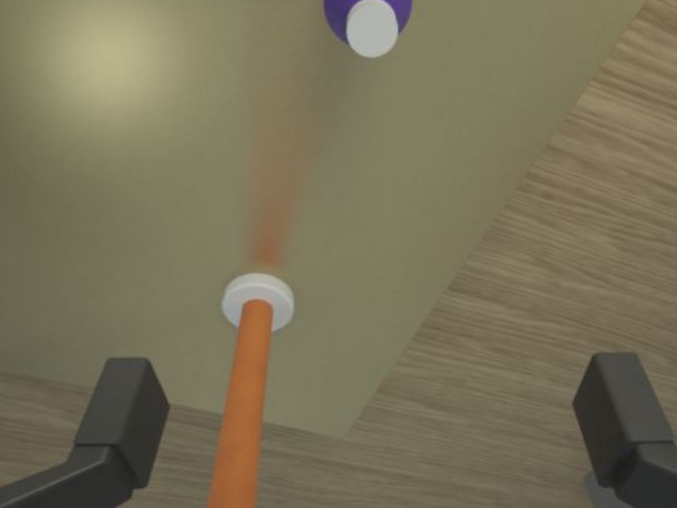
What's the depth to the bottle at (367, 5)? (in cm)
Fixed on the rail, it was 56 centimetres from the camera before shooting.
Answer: 56
